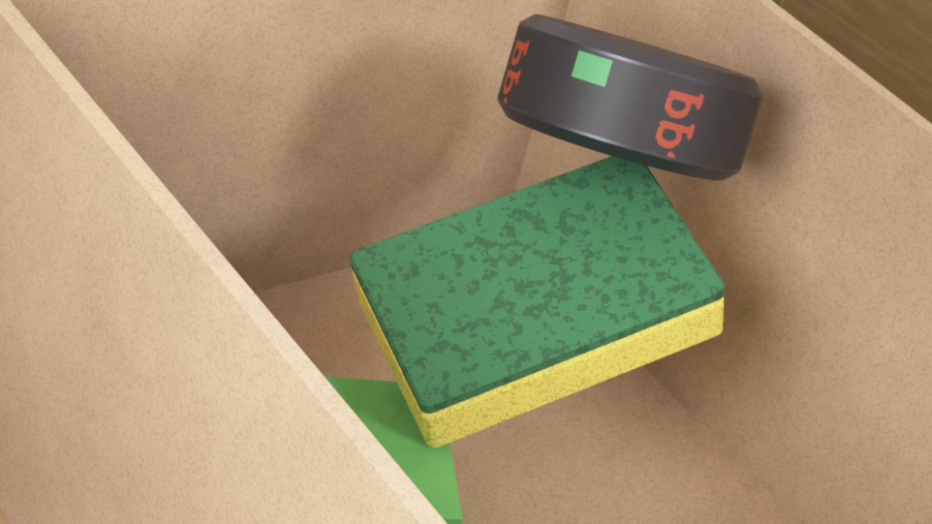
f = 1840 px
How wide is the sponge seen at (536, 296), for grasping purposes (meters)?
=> Roughly 0.071 meters
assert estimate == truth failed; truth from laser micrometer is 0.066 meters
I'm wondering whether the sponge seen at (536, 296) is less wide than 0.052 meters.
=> No
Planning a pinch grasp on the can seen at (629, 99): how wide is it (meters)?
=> Roughly 0.034 meters
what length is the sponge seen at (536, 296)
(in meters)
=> Roughly 0.099 meters
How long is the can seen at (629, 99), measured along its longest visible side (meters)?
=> Roughly 0.077 meters
